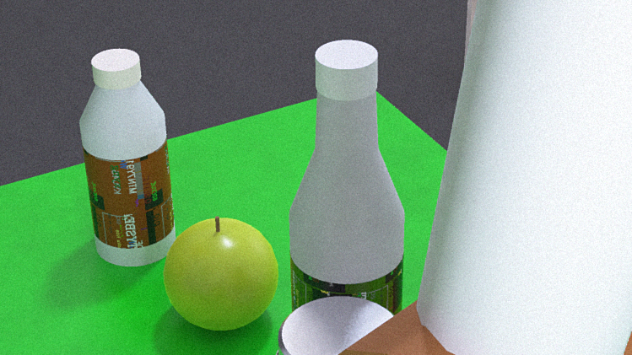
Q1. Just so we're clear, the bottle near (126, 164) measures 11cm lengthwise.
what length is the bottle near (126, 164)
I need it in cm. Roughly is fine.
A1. 11cm.

